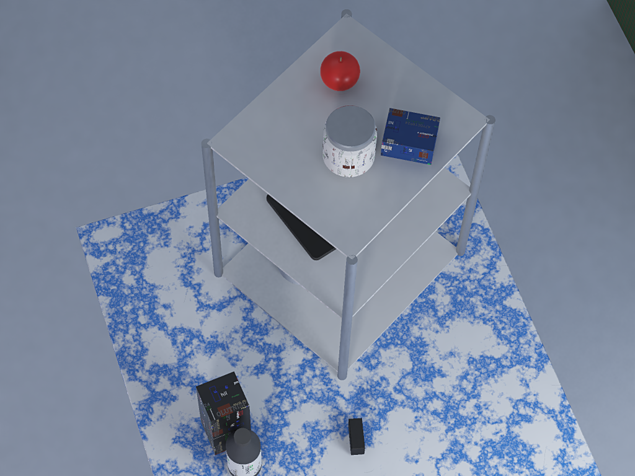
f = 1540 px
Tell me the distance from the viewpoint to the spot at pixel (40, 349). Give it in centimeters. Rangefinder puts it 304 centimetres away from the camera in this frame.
304 centimetres
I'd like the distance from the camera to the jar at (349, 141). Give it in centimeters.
~207 centimetres
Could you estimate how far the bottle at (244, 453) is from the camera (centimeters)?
~229 centimetres
